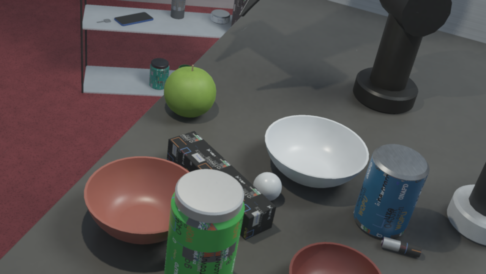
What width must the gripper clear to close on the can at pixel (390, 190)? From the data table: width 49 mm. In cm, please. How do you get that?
True span = 4.9 cm, as given
Answer: 4.9 cm
